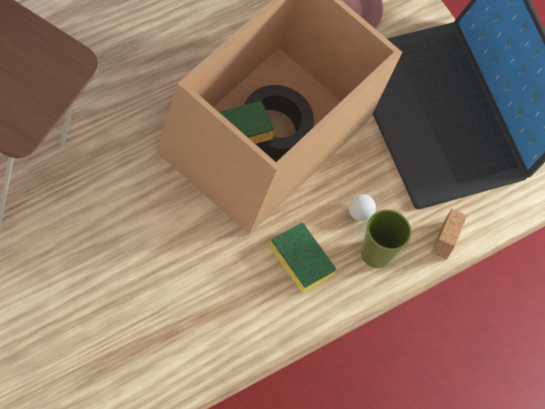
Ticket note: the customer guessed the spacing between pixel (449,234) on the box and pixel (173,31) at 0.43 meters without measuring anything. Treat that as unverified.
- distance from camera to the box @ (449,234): 3.38 meters
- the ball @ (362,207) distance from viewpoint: 3.38 meters
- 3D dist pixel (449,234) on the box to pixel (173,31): 0.56 meters
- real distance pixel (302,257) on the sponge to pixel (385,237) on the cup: 0.14 meters
